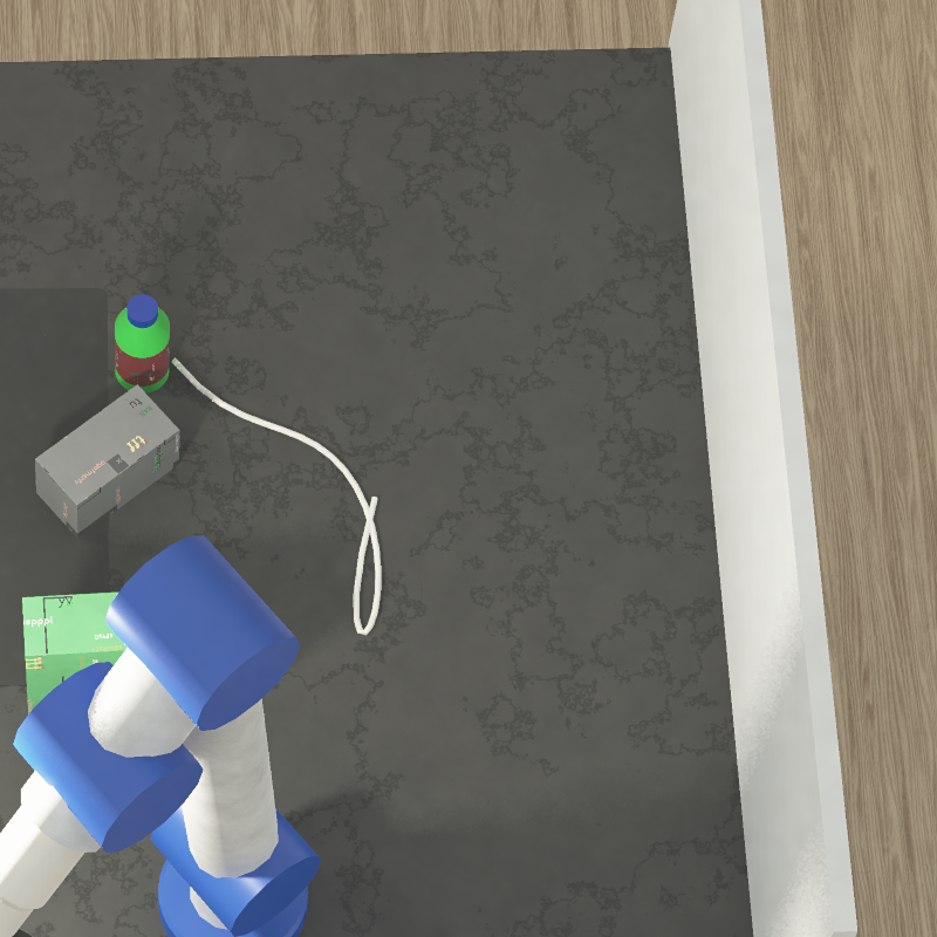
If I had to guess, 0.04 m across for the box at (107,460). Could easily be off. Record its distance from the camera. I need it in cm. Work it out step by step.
Actual span ≈ 8.8 cm
Edge pixels: (81, 425), (134, 496)
Span in the image = √((134 - 81)² + (496 - 425)²) = 89 px
Focal length ≈ 4530 px
Depth = focal length × actual span / span in the image = 4530 × 8.8 / 89 = 447.9 cm
